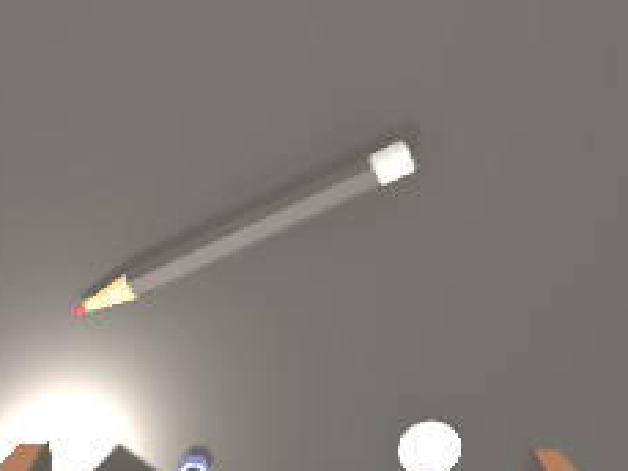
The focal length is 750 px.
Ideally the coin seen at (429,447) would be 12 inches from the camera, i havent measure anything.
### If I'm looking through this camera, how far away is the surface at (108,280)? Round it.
That's 10 inches.

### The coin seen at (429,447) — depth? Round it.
Approximately 11 inches.

